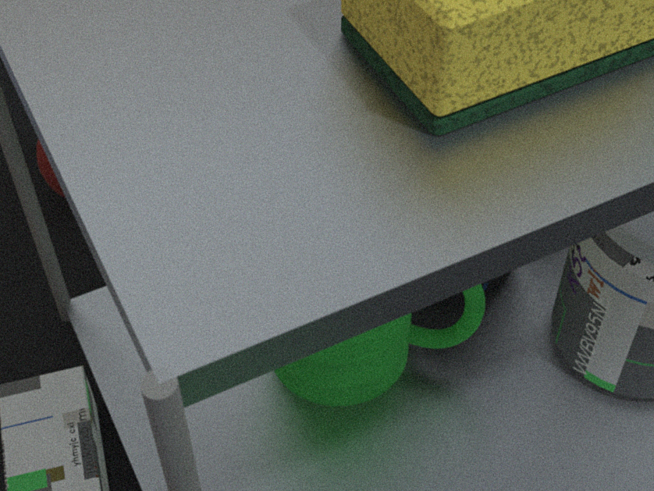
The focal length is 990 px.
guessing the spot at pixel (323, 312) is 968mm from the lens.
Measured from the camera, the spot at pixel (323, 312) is 235mm away.
